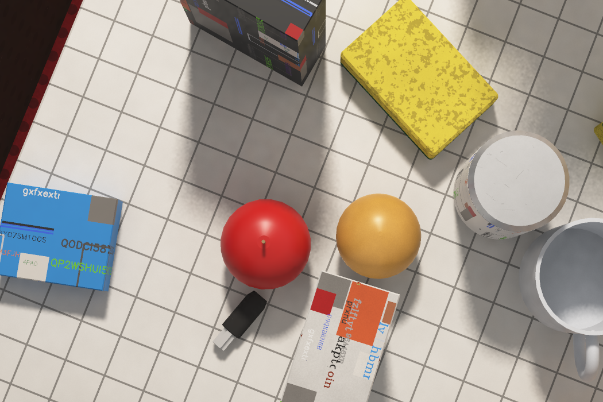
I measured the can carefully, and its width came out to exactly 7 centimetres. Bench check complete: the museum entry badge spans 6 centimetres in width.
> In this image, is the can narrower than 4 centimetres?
No
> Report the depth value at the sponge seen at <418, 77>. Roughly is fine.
About 96 centimetres
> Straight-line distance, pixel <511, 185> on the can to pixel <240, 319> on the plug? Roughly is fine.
About 24 centimetres
